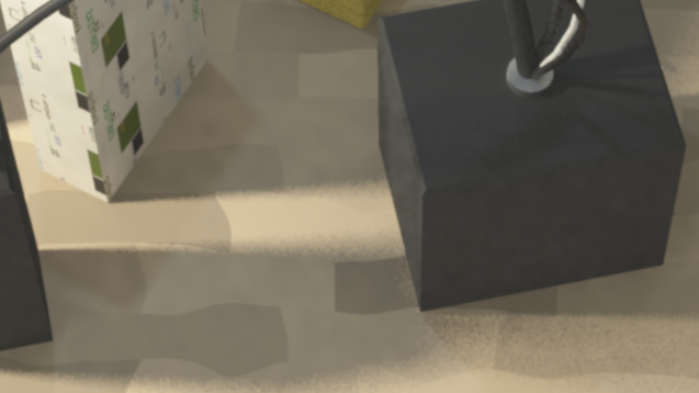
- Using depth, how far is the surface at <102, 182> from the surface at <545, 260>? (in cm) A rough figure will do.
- ~22 cm
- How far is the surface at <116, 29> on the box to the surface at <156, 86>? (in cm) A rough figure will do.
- ~8 cm
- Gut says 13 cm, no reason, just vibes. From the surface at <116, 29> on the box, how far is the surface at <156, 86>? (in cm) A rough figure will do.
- ~8 cm
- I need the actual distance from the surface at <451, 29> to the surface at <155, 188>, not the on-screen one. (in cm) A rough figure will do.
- ~19 cm
